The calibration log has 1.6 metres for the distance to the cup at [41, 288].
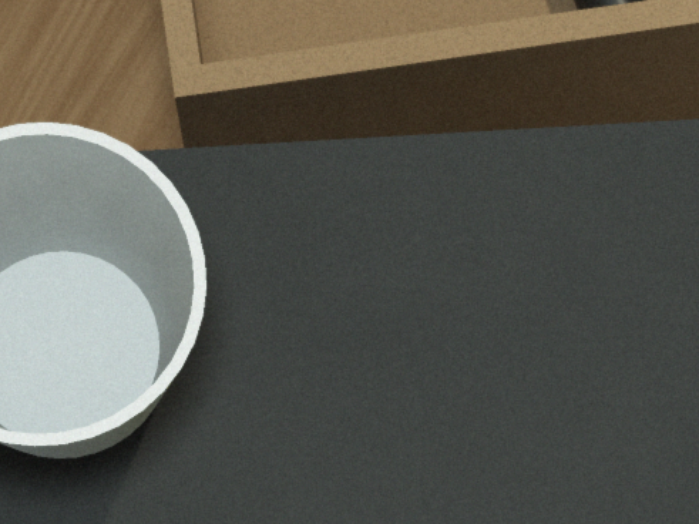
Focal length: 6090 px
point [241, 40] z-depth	2.25 metres.
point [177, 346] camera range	1.53 metres.
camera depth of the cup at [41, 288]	1.6 metres.
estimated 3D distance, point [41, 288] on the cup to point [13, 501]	0.06 metres.
